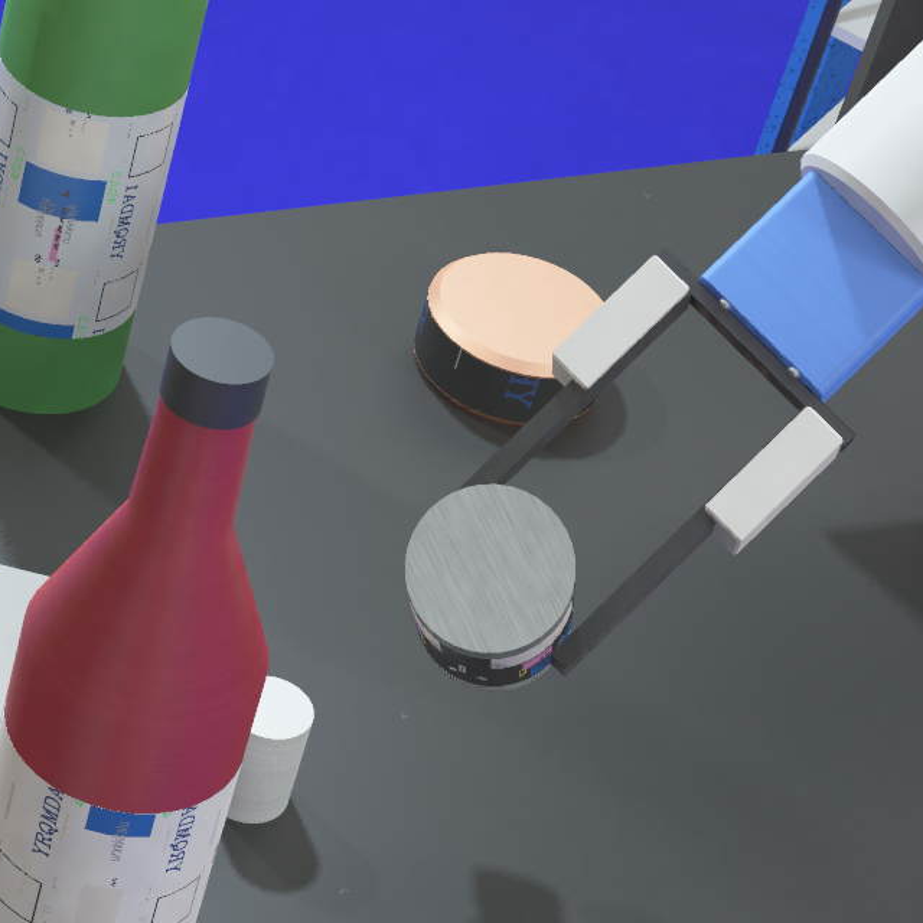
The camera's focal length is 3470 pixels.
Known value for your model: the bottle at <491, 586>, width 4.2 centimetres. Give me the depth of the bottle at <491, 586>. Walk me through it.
True span ≈ 4.2 cm (as stated)
Edge pixels: (407, 587), (574, 587)
Apparent span = 574 - 407 = 167 px
Distance = focal length * true span / apparent span = 3470 * 4.2 / 167 = 87.3 cm
